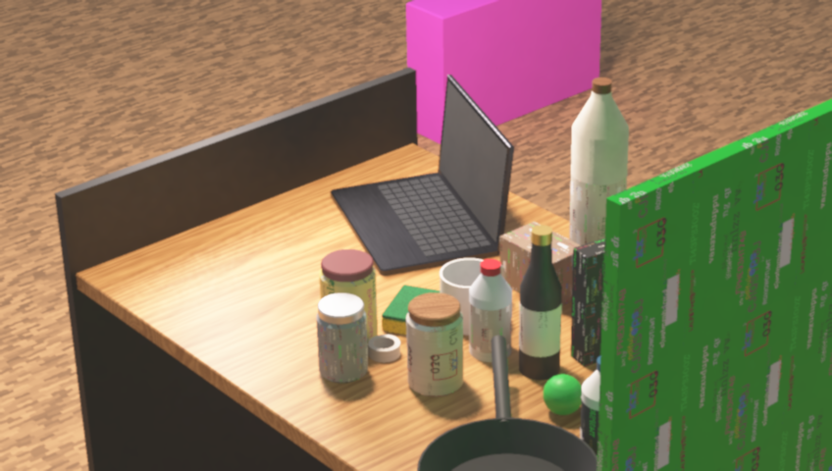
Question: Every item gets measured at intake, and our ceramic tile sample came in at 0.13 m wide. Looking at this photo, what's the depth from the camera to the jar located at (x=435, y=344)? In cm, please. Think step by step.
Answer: Real span ≈ 7.8 cm
Edge pixels: (407, 344), (462, 344)
Span in pixels = 462 - 407 = 55 px
Focal length ≈ 1880 px
Distance from the camera = focal length × real span / span in pixels = 1880 × 7.8 / 55 = 266.6 cm
